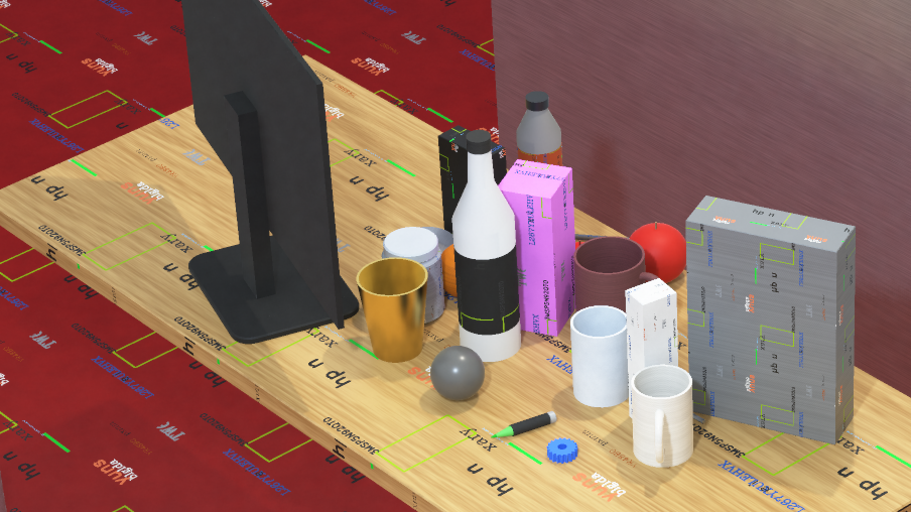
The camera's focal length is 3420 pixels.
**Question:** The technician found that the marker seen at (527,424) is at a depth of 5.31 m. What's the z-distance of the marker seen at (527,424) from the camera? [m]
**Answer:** 5.31 m

